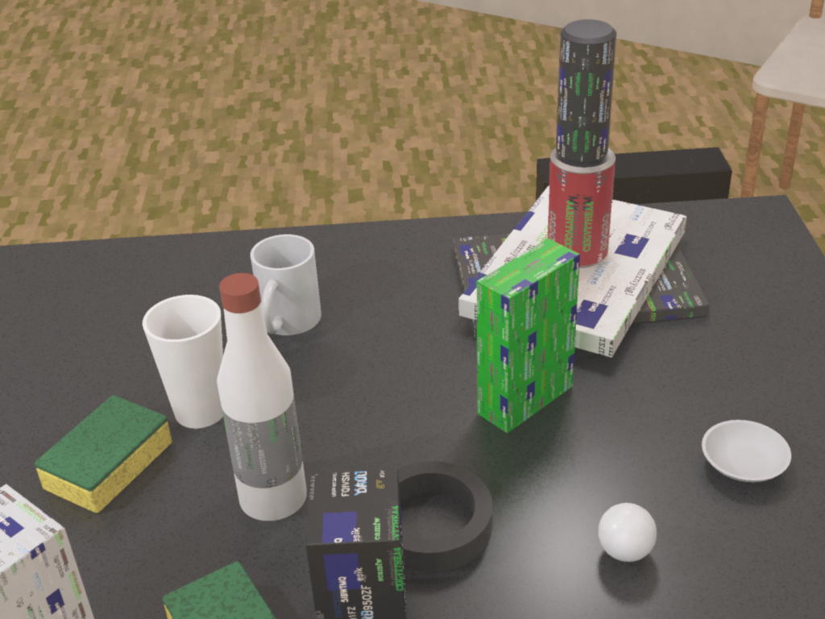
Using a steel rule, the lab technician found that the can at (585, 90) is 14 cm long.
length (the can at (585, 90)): 14 cm.
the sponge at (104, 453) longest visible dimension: 11.2 cm.
